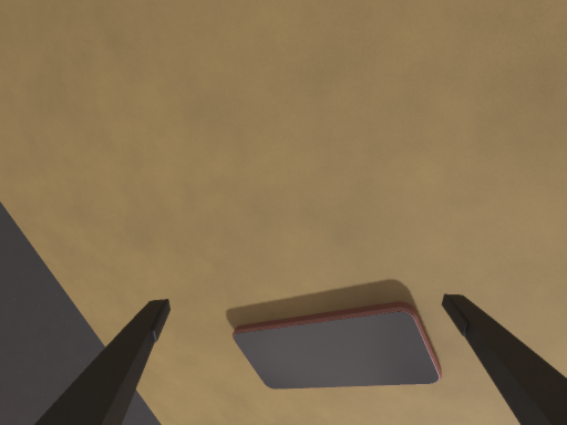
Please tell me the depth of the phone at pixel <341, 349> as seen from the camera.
About 0.227 m
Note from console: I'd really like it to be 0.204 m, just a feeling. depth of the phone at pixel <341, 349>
About 0.227 m
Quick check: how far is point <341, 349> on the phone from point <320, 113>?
About 0.159 m
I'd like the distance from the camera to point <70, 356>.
About 1.924 m
